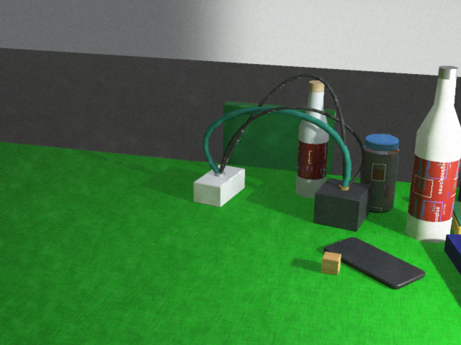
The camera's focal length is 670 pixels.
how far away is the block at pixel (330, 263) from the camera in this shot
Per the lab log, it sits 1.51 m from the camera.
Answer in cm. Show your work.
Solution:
Distance from the camera = 151.0 cm (from the question)
There's nothing to calculate: the depth is 151.0 cm.
